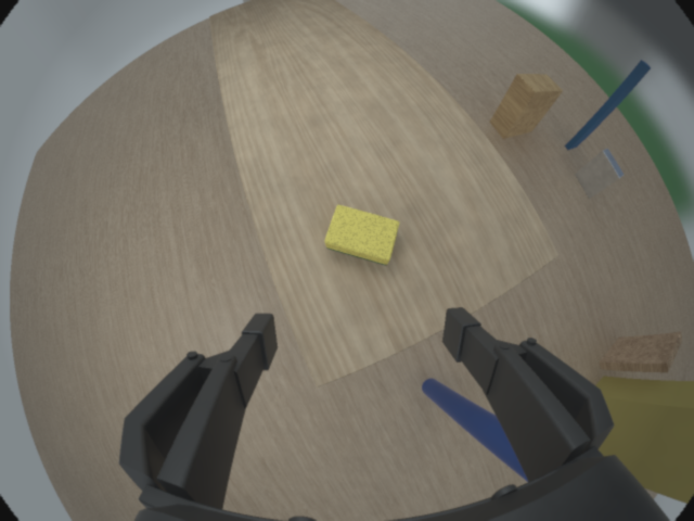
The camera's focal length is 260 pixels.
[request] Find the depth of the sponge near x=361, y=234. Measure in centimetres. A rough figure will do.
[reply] 41
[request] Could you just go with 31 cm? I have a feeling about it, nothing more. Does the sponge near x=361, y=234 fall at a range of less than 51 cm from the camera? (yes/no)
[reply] yes
